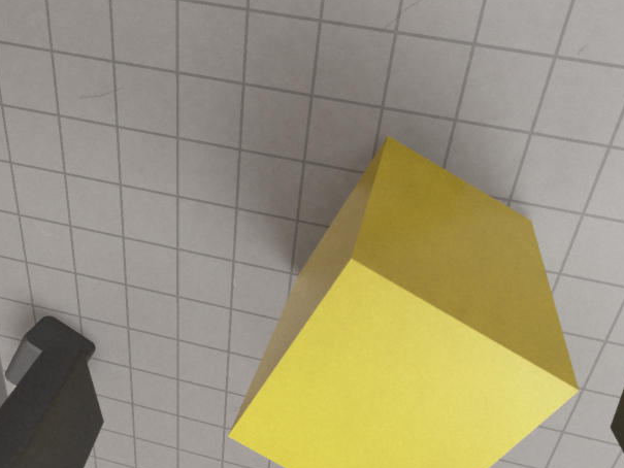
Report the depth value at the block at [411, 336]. ~11 centimeters.
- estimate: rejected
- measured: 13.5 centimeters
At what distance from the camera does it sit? 13.5 centimeters.
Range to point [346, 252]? ~14.2 centimeters.
